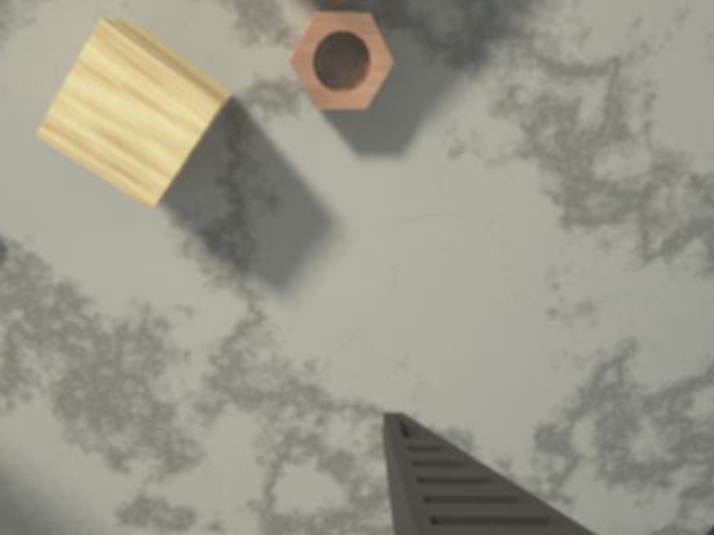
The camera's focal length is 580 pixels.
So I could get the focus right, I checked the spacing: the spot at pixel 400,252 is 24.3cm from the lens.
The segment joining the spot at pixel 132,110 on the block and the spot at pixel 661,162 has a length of 20.3cm.
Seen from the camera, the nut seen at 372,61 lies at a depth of 19.8cm.
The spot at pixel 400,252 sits 24.3cm from the camera.
